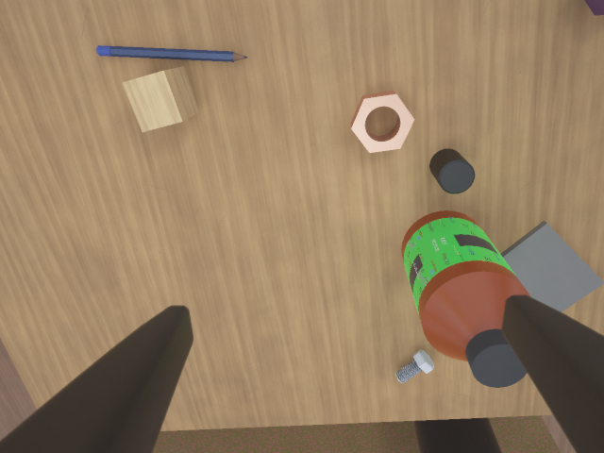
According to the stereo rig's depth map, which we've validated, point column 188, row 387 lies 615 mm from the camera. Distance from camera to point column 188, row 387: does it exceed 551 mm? yes
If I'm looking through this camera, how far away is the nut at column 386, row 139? approximately 433 mm
